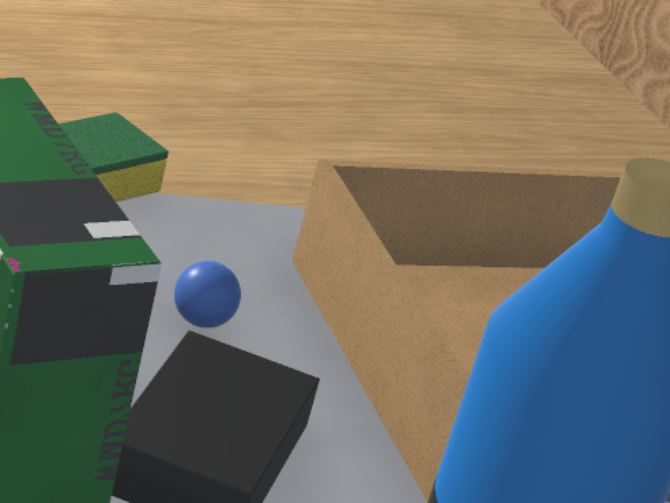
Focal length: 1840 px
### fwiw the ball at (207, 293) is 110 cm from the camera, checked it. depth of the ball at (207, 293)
From what you told me, 110 cm.

